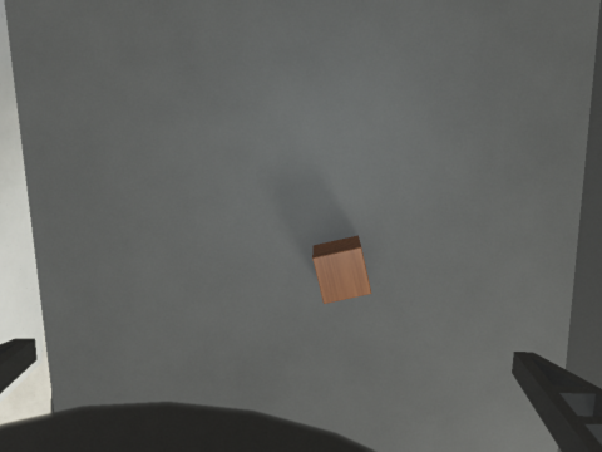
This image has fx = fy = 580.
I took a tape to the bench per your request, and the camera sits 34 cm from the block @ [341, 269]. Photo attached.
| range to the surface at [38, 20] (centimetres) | 34 |
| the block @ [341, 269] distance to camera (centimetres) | 34 |
